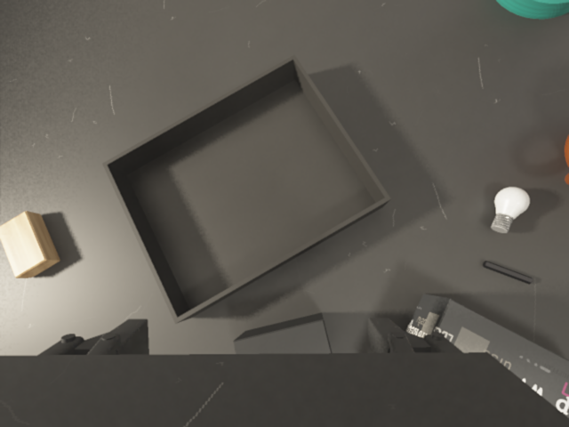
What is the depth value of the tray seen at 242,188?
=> 0.283 m
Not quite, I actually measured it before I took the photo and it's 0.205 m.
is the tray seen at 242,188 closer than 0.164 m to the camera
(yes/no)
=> no
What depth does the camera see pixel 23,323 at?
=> 0.203 m
